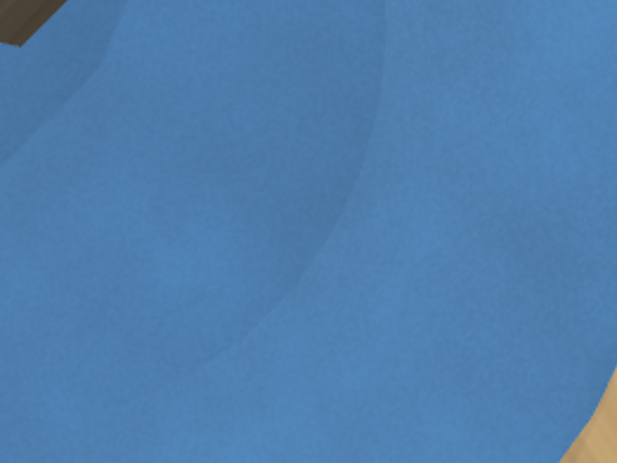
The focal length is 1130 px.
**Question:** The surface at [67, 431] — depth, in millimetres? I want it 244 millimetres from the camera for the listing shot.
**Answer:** 183

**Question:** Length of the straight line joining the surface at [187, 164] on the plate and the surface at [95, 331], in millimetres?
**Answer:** 30

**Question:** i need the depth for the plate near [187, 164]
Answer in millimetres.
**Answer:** 176

